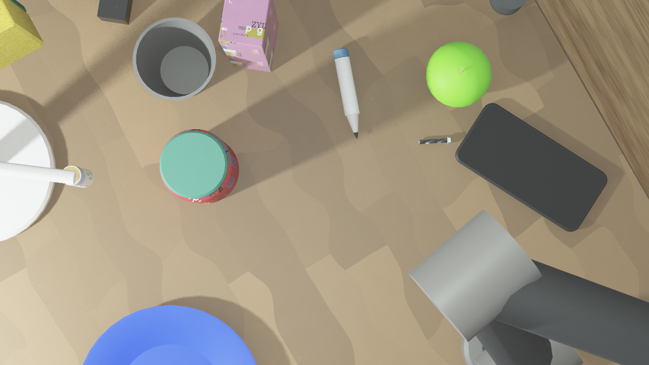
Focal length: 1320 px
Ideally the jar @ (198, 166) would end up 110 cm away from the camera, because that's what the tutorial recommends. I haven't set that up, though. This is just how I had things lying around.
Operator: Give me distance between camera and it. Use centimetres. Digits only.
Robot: 117.4
